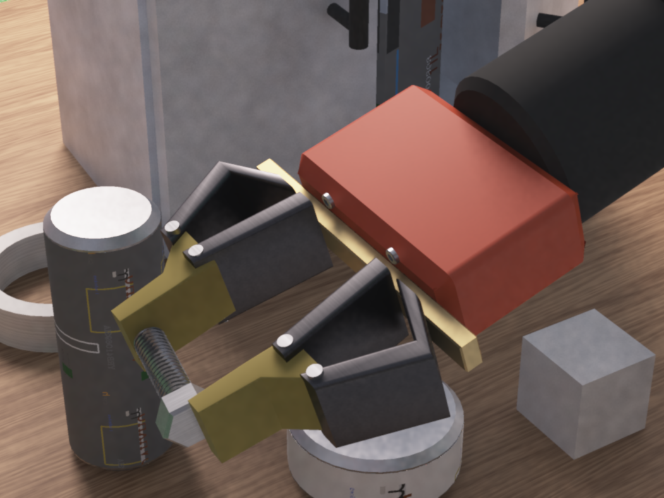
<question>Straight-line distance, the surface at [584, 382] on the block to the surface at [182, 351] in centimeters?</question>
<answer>22.5 cm</answer>
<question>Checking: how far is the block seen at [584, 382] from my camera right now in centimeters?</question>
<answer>70.8 cm</answer>
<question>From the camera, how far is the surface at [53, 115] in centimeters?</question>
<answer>103.7 cm</answer>
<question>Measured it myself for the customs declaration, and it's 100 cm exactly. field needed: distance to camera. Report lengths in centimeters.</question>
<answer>100 cm</answer>
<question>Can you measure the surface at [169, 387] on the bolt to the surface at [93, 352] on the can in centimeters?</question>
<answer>26.3 cm</answer>
